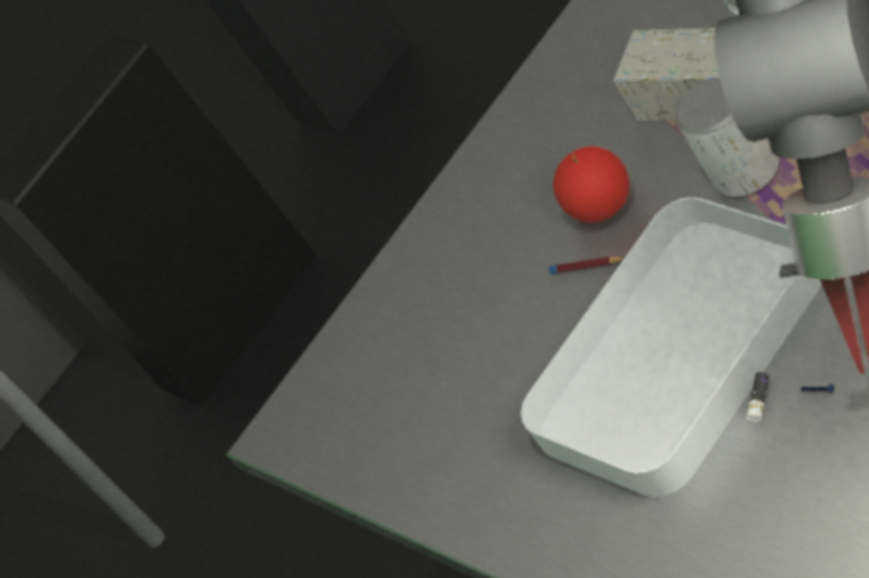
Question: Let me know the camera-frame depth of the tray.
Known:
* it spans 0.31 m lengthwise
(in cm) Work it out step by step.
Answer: Real size = 31.0 cm (your figure)
Opposite edges: (586, 470), (759, 218)
Size in the image = √((759 − 586)² + (470 − 218)²) = 306 px
Focal length ≈ 2570 px
Distance = focal length × real size ÷ size in the image = 2570 × 31.0 ÷ 306 = 260.4 cm
